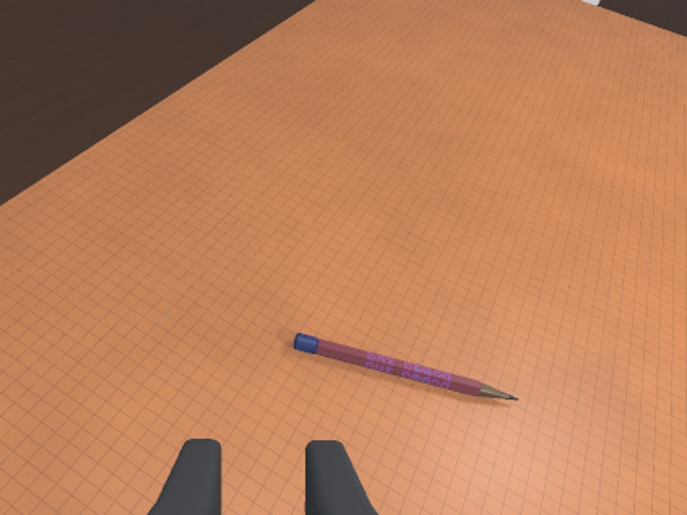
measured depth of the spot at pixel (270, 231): 14 inches.
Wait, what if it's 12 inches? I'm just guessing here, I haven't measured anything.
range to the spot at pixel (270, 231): 14 inches.
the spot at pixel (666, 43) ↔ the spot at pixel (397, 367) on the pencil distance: 27 inches.
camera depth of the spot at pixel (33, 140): 56 inches.
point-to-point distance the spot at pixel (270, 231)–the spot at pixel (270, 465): 6 inches.
